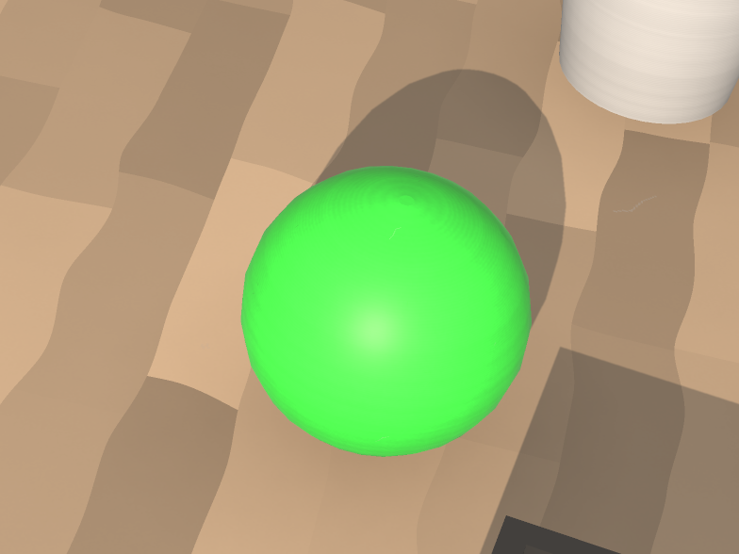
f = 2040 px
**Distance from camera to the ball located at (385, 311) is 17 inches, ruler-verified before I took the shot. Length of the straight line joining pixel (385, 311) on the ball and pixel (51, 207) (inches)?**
about 5.1 inches

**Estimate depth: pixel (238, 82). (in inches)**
about 22.7 inches

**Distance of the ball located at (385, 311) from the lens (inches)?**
17 inches

